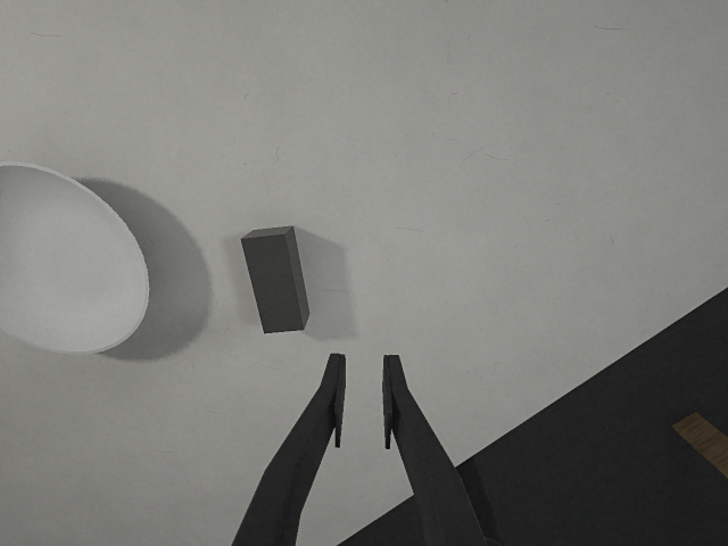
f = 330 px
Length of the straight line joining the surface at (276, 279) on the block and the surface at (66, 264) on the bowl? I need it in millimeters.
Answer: 199 mm
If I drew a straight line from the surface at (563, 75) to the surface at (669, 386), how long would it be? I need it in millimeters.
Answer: 1329 mm
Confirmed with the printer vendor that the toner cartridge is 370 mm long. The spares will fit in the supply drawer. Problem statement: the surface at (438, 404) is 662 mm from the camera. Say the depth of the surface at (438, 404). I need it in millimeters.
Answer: 662 mm
